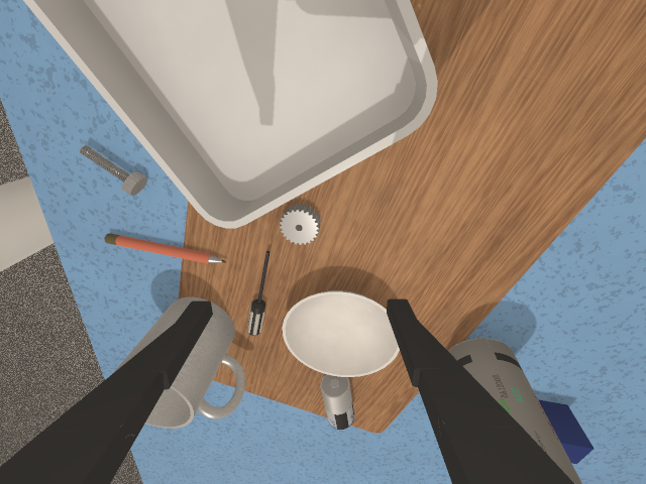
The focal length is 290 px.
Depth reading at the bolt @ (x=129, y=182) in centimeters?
The bolt @ (x=129, y=182) sits about 23.5 cm away.
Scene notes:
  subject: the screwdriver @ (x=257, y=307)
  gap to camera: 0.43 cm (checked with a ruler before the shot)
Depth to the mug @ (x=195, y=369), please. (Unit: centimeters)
The mug @ (x=195, y=369) sits about 25.8 cm away.
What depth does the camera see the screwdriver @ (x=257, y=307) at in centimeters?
0.43 cm can't be right. It looks like about 28.9 cm.
